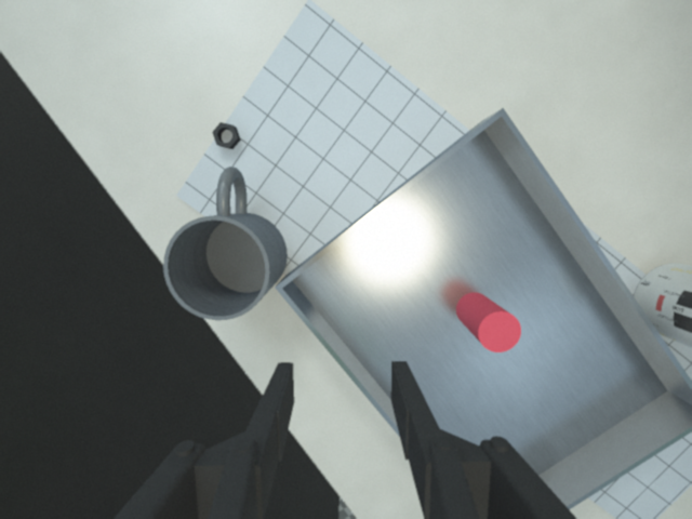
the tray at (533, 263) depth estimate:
33.4 centimetres
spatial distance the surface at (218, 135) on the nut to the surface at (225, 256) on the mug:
10.6 centimetres
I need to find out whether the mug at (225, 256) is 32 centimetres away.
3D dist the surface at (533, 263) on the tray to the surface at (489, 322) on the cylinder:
9.2 centimetres
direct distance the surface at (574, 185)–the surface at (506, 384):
19.4 centimetres
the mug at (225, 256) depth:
33.5 centimetres
